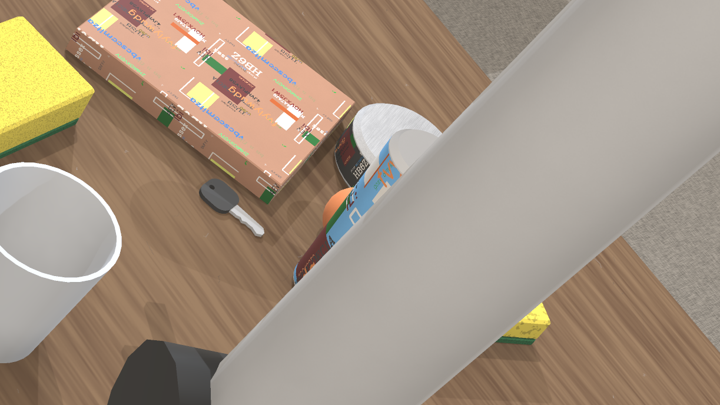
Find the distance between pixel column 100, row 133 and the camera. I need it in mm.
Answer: 1172 millimetres
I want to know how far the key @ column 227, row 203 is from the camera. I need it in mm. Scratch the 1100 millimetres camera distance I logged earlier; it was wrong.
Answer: 1183 millimetres
